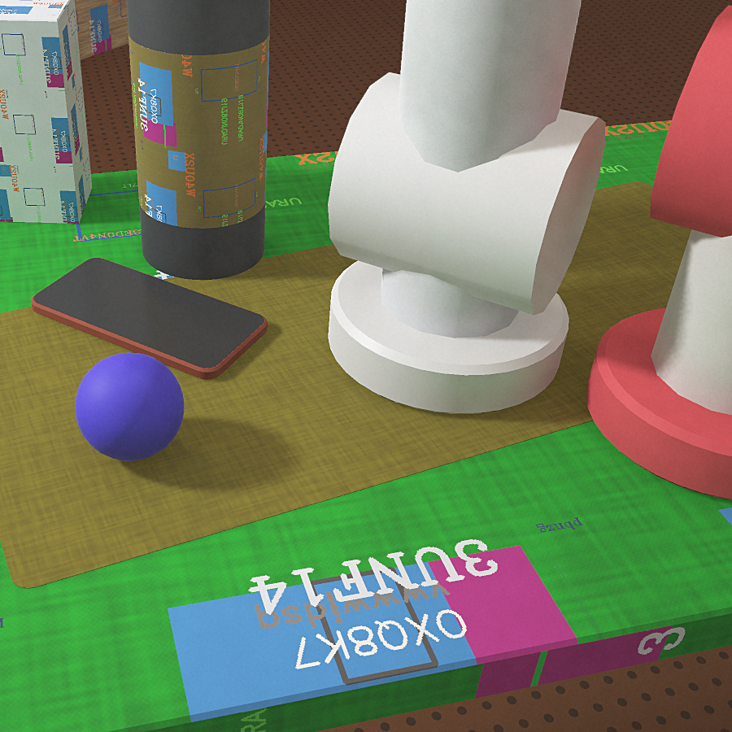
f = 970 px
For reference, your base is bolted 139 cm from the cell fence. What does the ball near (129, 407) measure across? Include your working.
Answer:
Distance from the camera ≈ 49.2 cm
Edge pixels: (76, 407), (183, 407)
Size in pixels = 183 - 76 = 107 px
True size = distance from the camera × size in pixels / focal length = 49.2 × 107 / 970 = 5.4 cm
